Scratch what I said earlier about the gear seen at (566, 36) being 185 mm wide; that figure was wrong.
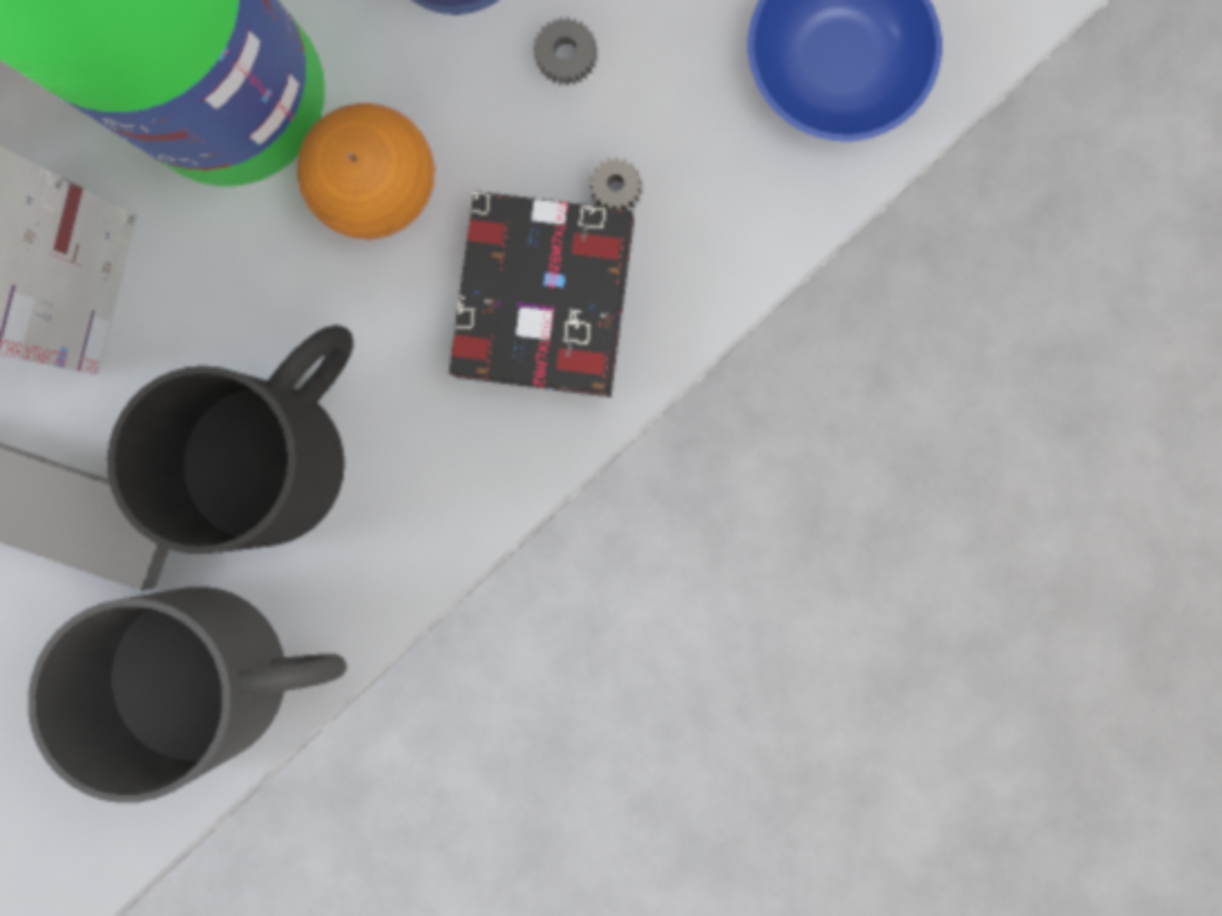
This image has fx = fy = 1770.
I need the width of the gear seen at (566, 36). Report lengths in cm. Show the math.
Depth ≈ 79.1 cm
Opposite edges: (535, 51), (597, 51)
Size in pixels = 597 − 535 = 62 px
Physical size = depth × size in pixels ÷ focal length = 79.1 × 62 ÷ 1770 = 2.8 cm
